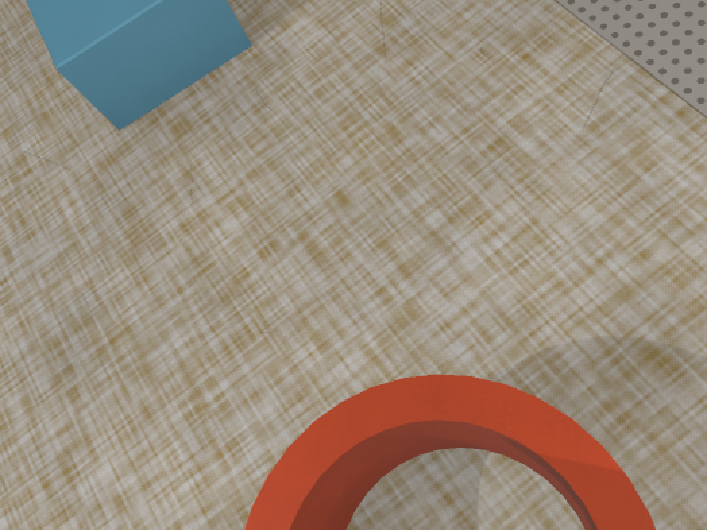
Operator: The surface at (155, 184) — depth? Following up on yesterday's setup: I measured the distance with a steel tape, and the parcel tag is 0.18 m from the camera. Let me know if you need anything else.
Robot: Depth: 0.278 m.
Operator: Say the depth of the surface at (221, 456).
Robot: Looks like 0.225 m.
